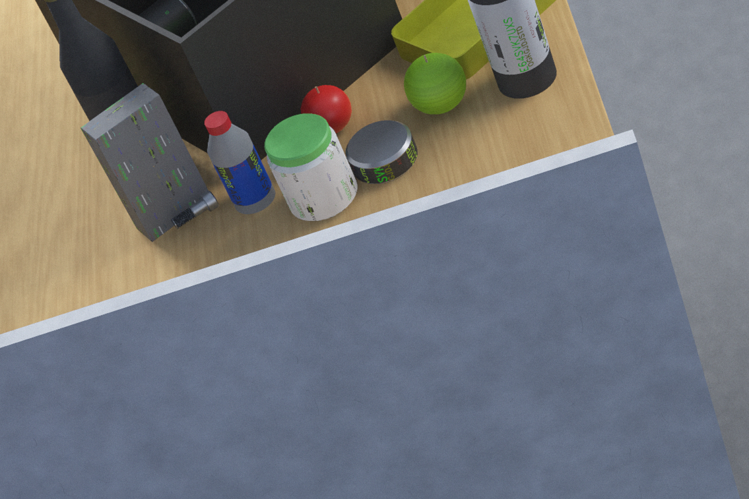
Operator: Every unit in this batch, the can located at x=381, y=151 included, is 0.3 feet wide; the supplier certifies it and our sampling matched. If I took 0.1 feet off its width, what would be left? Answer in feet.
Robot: 0.2 feet.
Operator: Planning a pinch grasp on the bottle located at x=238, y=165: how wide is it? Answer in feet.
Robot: 0.2 feet.
